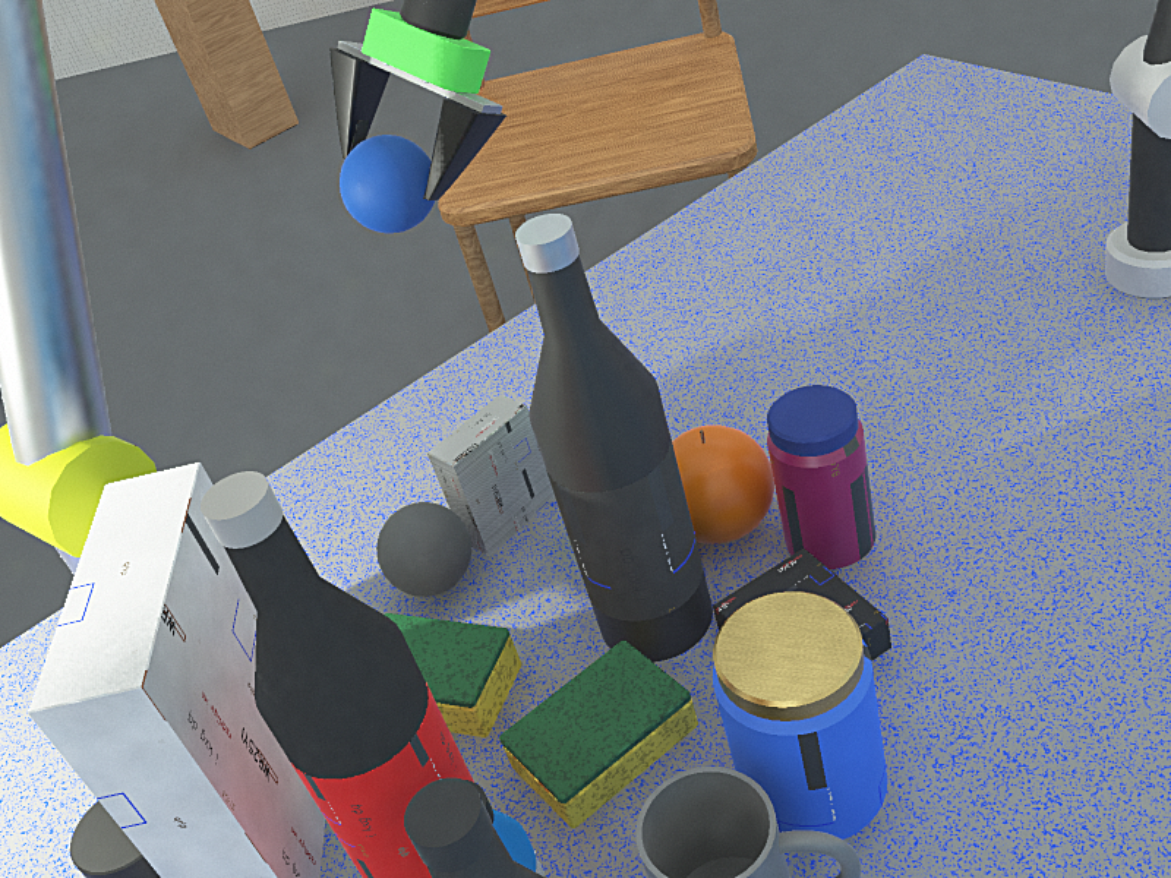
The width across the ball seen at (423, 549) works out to 7 centimetres.
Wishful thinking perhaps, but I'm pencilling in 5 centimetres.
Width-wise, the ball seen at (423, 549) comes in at 7 centimetres.
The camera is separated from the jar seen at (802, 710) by 61 centimetres.
